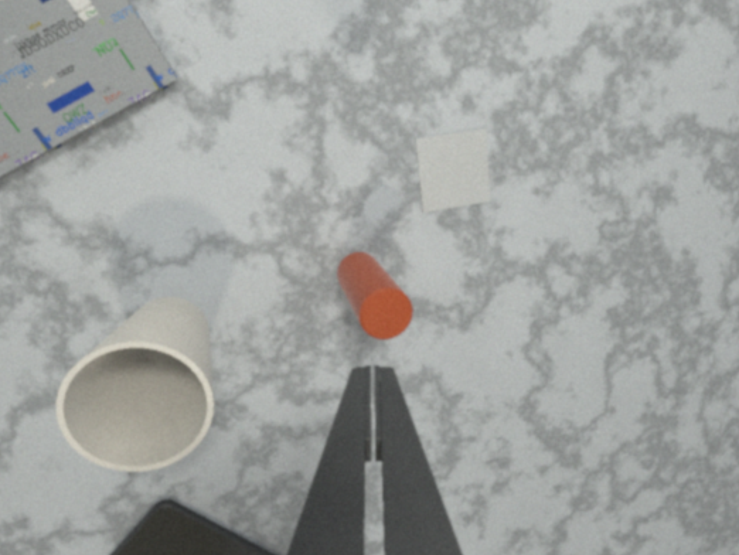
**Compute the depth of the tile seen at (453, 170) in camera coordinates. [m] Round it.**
0.35 m.

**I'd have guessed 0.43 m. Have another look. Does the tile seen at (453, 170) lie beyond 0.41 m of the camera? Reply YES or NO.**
NO.

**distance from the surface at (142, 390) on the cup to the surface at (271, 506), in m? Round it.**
0.16 m.

